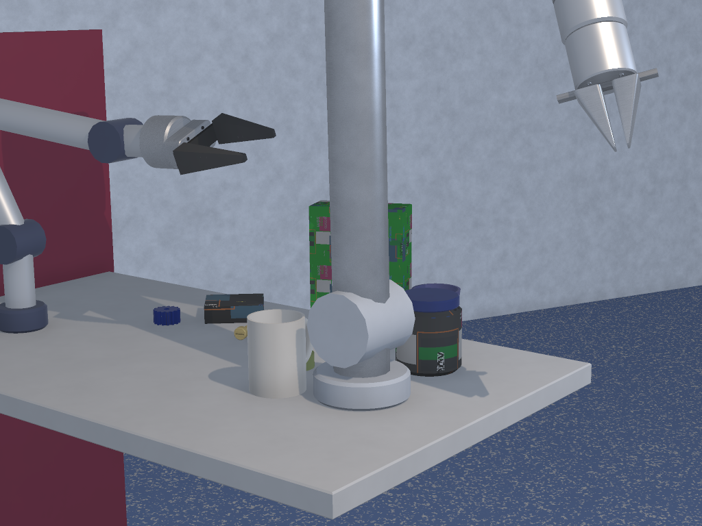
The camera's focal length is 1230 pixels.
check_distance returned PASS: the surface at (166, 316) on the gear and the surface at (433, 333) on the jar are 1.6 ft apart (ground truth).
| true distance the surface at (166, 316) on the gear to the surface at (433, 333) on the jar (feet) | 1.6 |
